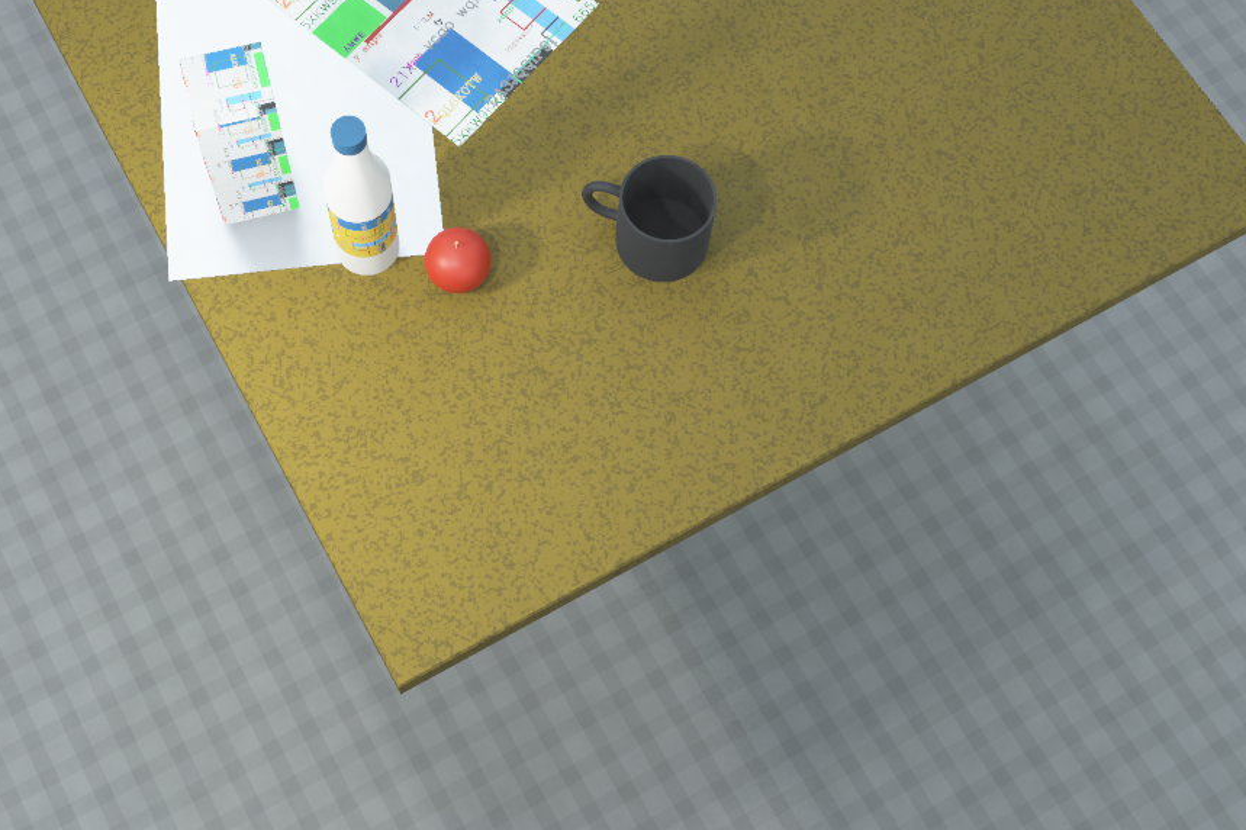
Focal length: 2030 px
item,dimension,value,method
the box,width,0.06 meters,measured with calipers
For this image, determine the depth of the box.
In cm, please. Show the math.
True span ≈ 6.0 cm (as stated)
Endpoints: (199, 143), (279, 124)
Apparent span = sqrt((279 - 199)^2 + (143 - 124)^2) = 82 px
Depth = focal length * true span / apparent span = 2030 * 6.0 / 82 = 148.5 cm
